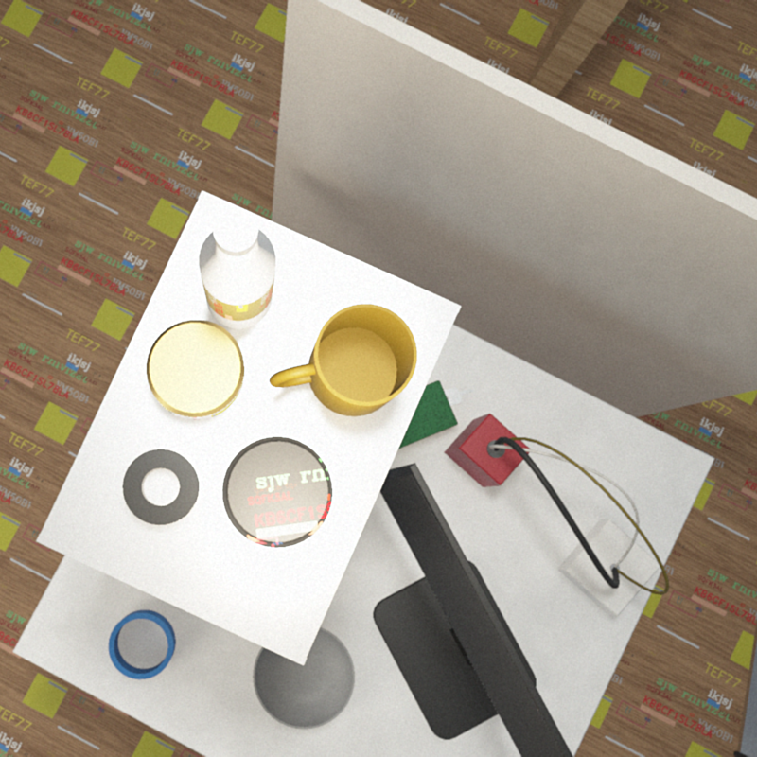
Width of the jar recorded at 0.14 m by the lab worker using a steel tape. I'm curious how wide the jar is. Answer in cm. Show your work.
Physical span ≈ 14.0 cm, as given
Answer: 14.0 cm
